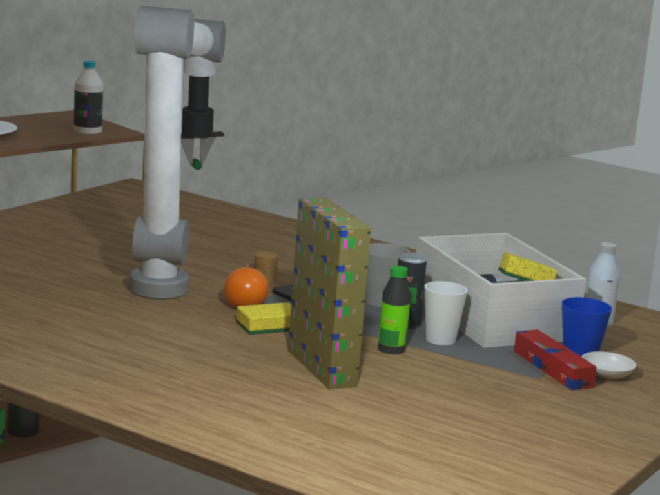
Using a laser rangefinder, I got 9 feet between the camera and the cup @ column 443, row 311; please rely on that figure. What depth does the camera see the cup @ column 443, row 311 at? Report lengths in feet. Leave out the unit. 9
